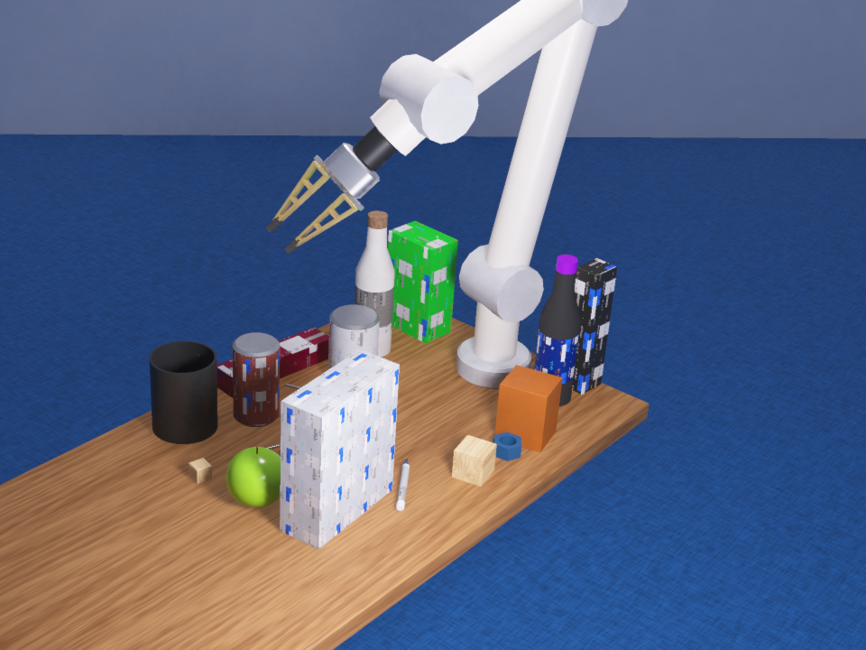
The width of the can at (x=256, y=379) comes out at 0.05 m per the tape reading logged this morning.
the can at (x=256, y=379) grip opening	0.05 m
